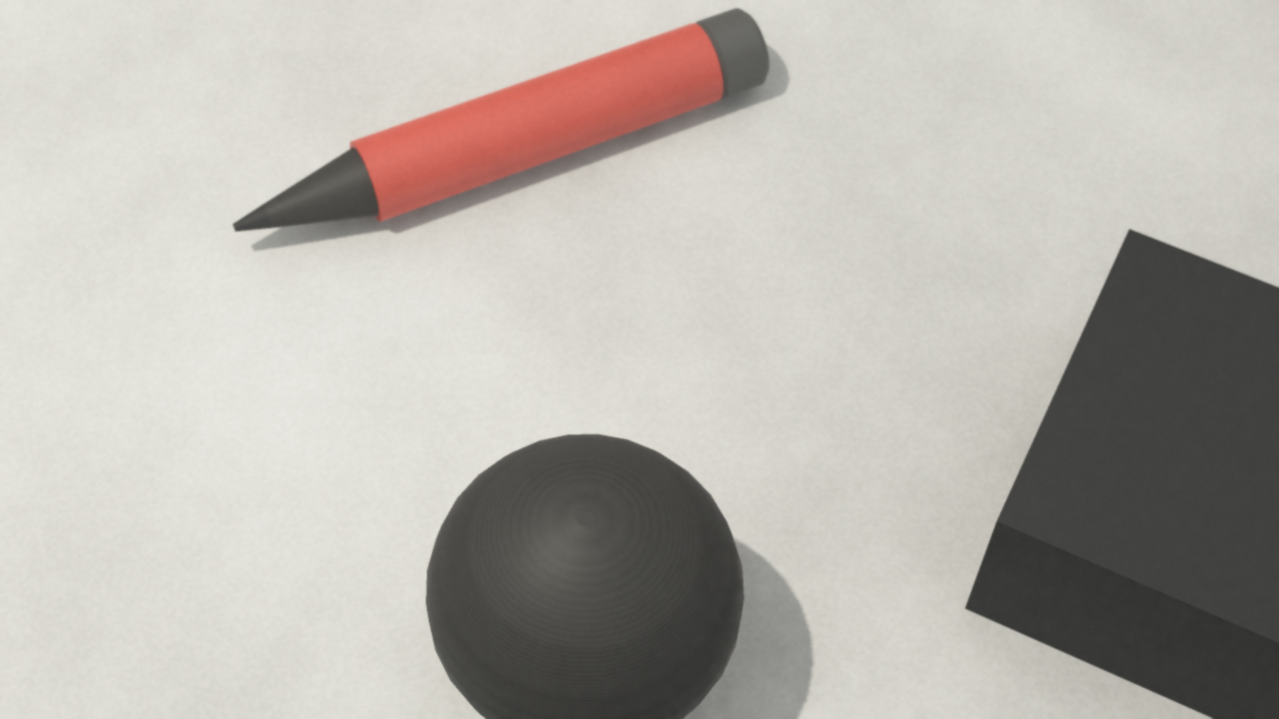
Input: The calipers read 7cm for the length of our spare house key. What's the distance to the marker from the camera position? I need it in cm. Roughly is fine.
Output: 31cm
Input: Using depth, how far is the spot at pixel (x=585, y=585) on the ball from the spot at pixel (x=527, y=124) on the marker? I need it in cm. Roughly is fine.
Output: 9cm
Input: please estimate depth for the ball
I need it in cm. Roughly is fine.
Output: 24cm
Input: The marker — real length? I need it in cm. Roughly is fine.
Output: 9cm
